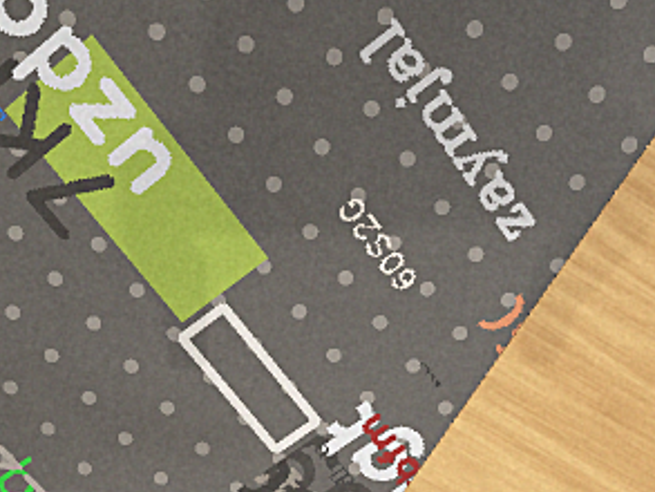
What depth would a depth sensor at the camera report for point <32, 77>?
Estimated at 21.1 centimetres.
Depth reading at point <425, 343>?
22.4 centimetres from the camera.
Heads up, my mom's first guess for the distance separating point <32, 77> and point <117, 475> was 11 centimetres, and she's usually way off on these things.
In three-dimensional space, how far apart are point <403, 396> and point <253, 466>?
Close to 4.3 centimetres.
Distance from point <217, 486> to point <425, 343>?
That's roughly 6.6 centimetres.
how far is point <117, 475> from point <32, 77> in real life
It's about 10.1 centimetres.
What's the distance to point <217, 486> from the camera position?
About 23.2 centimetres.
